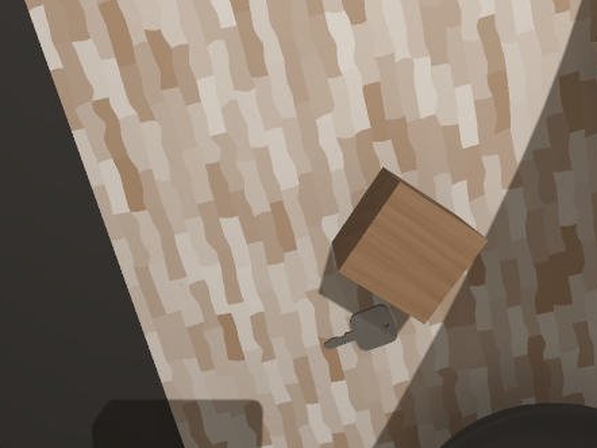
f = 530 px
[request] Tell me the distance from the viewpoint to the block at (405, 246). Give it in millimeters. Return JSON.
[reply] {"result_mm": 269}
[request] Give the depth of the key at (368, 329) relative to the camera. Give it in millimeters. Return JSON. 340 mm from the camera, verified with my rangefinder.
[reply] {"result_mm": 340}
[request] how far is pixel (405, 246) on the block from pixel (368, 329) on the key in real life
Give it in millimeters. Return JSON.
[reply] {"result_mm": 89}
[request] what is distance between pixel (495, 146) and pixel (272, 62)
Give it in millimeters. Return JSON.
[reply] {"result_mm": 139}
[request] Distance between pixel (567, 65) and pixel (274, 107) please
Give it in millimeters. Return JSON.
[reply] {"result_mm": 168}
